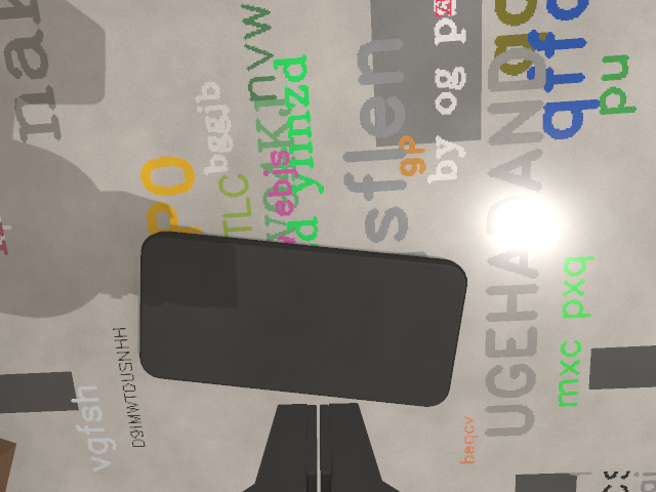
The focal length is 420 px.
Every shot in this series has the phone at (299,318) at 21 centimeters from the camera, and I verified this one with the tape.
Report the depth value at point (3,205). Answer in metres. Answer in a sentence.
Along the camera's viewing axis, point (3,205) is 0.212 metres out.

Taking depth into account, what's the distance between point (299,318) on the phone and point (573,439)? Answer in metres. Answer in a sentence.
Point (299,318) on the phone and point (573,439) are 0.161 metres apart.

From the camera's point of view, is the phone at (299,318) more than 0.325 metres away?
no

